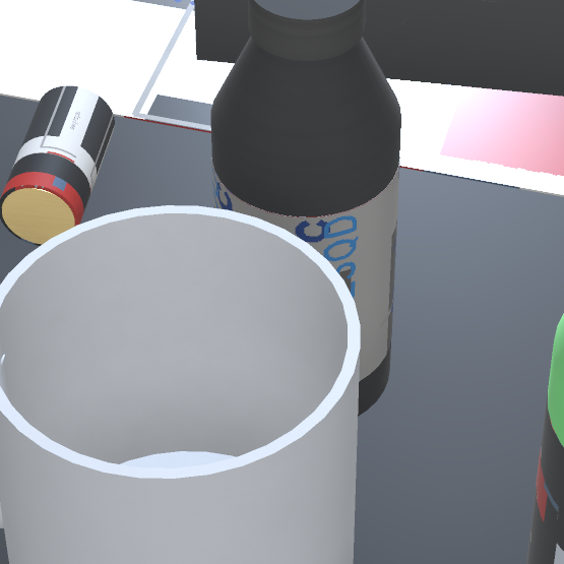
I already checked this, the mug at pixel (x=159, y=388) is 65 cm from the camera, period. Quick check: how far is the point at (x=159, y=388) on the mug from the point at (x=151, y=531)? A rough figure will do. 11 cm.
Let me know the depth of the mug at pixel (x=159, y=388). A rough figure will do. 65 cm.
